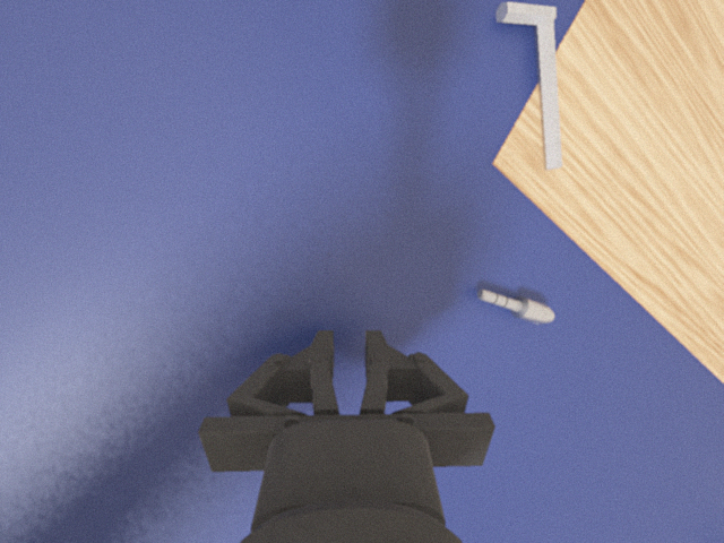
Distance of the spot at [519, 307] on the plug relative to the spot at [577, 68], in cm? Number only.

15.2

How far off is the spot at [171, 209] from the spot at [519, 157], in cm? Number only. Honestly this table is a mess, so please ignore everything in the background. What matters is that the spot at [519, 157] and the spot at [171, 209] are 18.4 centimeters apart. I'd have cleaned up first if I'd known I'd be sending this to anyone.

18.4

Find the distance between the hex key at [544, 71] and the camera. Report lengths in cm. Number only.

17.8

